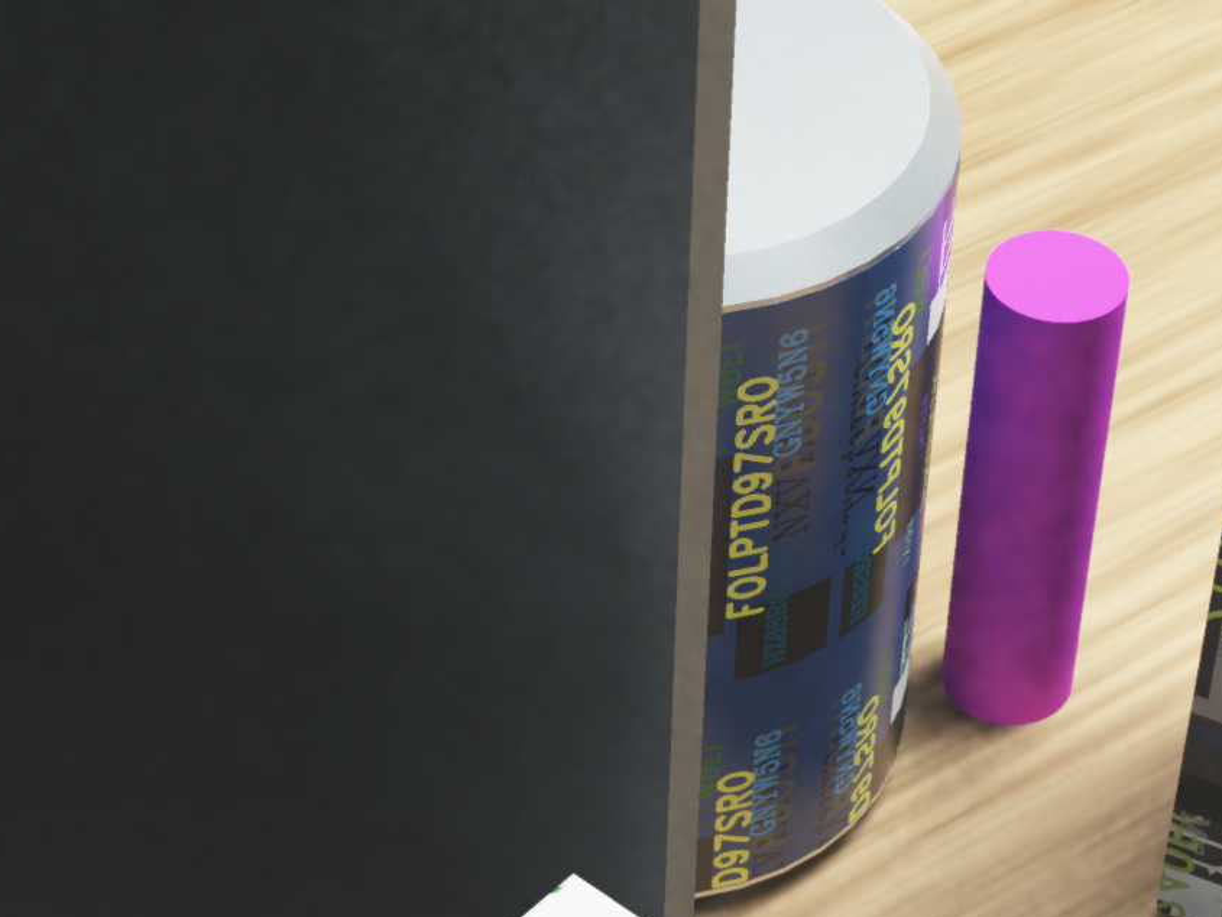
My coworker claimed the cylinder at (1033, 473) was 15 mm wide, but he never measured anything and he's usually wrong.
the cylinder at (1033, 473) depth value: 496 mm
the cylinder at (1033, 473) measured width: 18 mm
